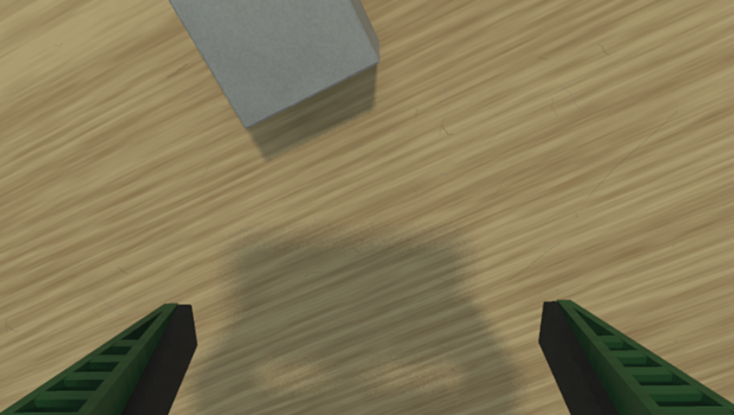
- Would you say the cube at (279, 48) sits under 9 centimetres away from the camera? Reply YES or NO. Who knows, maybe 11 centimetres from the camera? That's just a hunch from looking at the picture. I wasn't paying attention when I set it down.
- NO.
